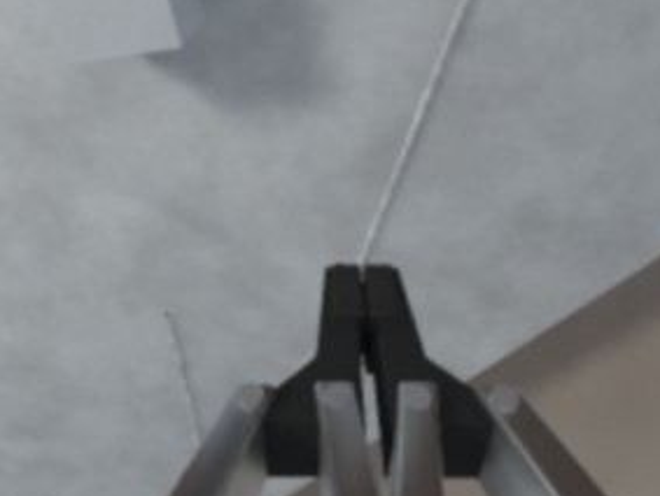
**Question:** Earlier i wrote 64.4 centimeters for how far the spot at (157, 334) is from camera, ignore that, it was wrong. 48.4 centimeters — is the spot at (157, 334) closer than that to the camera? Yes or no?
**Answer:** Yes

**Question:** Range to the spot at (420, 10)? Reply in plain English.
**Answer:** Relative to the camera, the spot at (420, 10) sits at a depth of 21.1 centimeters.

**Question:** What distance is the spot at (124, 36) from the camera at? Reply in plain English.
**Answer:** The spot at (124, 36) sits 17 centimeters from the camera.

